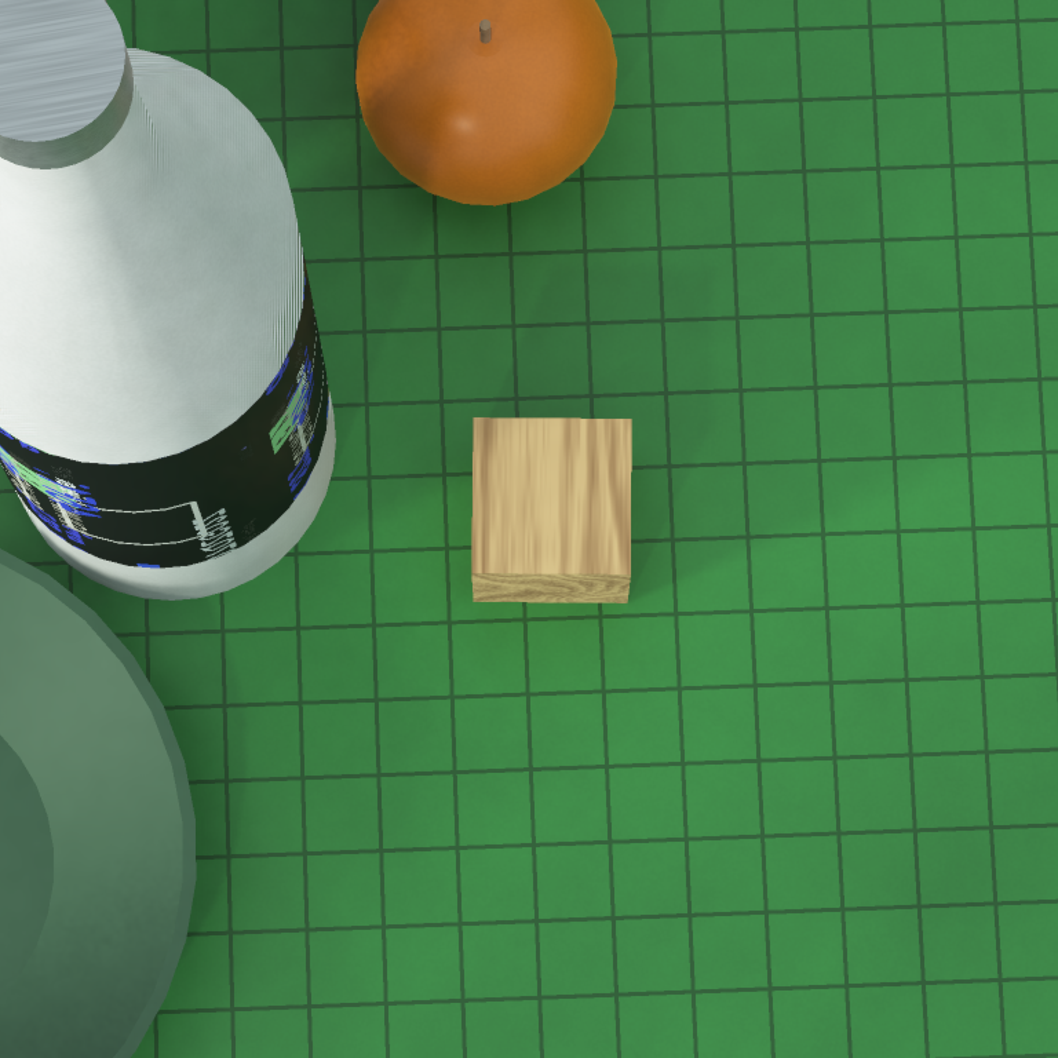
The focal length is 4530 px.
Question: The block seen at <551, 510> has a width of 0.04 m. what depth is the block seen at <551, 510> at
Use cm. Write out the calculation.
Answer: Physical span = 4.0 cm (given)
Edges: (473, 509), (630, 511)
Apparent span = sqrt((630 - 473)**2 + (511 - 509)**2) = 157 px
Distance = focal length * physical span / apparent span = 4530 * 4.0 / 157 = 115.4 cm
